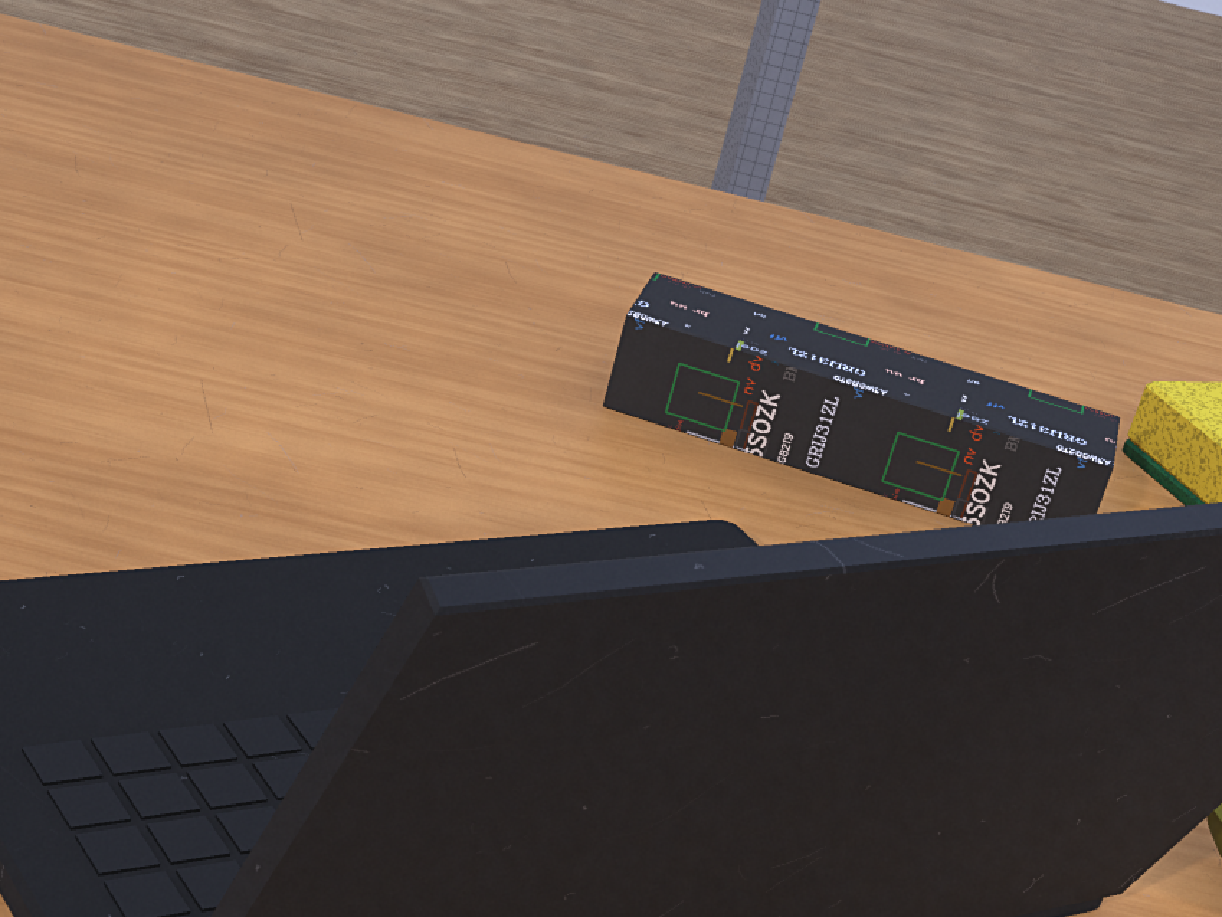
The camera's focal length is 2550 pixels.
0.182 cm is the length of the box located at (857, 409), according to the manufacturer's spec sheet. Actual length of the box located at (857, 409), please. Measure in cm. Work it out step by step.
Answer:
0.182 cm can't be right, so I'll go by the picture.
Distance ~ 92.4 cm
Edges: (620, 337), (1104, 489)
Size in pixels = sqrt((1104 - 620)**2 + (489 - 337)**2) = 507 px
Real size = distance * size in pixels / focal length = 92.4 * 507 / 2550 = 18.4 cm
